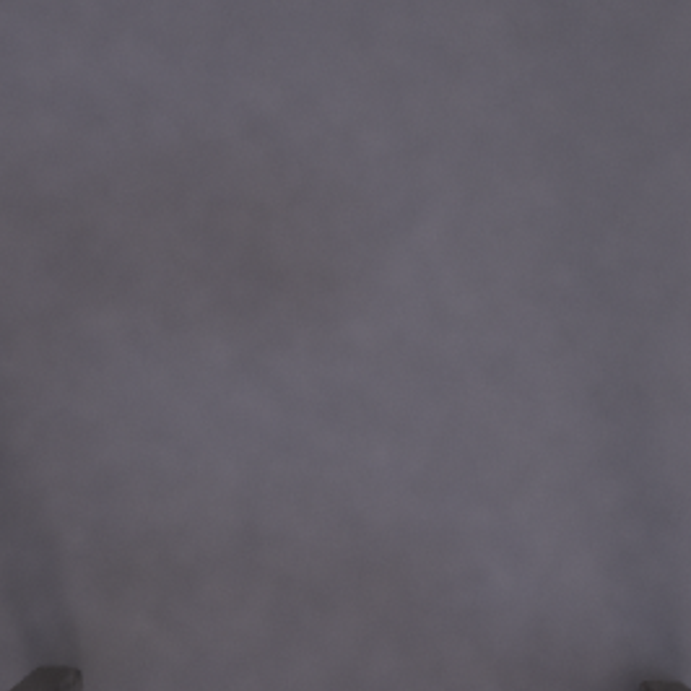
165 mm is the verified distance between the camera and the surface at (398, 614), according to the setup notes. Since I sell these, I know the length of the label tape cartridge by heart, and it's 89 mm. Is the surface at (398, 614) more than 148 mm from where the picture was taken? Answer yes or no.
Yes

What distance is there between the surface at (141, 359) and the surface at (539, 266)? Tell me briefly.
Going straight from the surface at (141, 359) to the surface at (539, 266) covers 76 mm.

